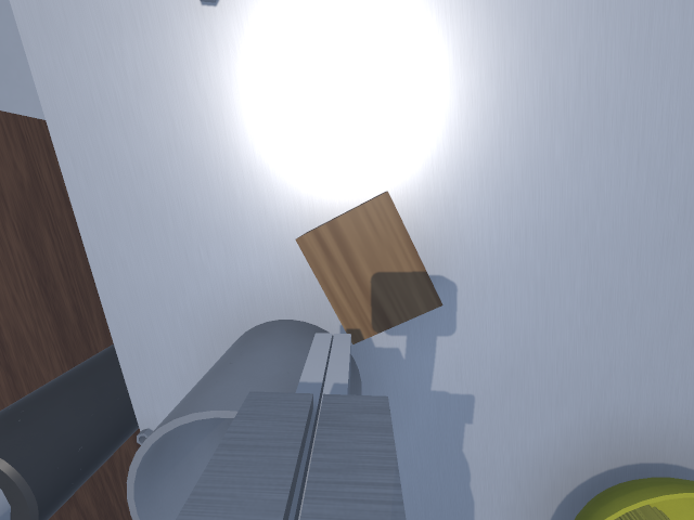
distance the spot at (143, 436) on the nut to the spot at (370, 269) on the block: 20.2 cm
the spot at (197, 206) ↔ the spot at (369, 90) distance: 11.4 cm
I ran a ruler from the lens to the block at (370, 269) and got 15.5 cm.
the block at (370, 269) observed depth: 15.5 cm
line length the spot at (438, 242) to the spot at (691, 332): 14.7 cm
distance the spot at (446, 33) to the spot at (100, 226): 21.8 cm
